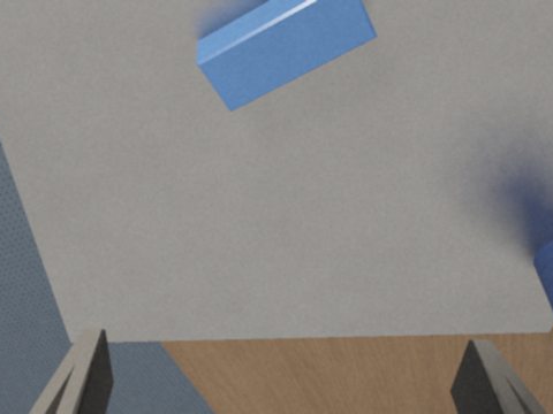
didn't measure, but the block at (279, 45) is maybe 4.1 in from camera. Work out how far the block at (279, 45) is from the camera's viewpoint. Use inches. 10.8
